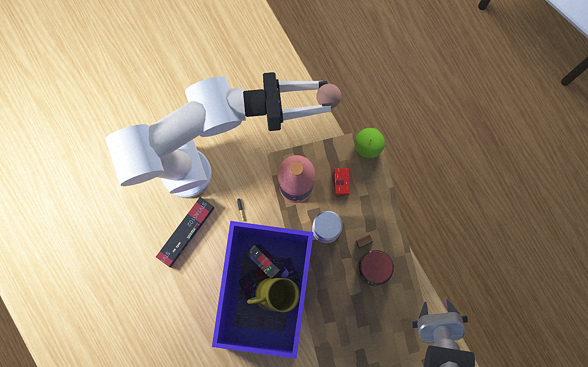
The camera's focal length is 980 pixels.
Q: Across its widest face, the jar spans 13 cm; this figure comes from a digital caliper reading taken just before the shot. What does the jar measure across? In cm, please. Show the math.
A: True size = 13.0 cm (given)
So the width is 13.0 cm.
